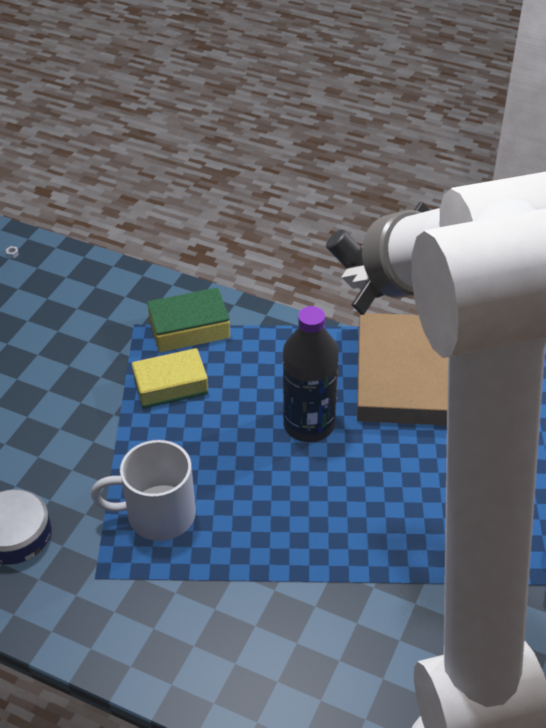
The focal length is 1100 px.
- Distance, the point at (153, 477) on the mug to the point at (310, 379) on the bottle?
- 21.7 cm
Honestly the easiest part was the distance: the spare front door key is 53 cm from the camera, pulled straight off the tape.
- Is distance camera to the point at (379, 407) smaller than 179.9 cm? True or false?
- true
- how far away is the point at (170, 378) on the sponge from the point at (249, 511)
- About 21.1 cm, straight-line.
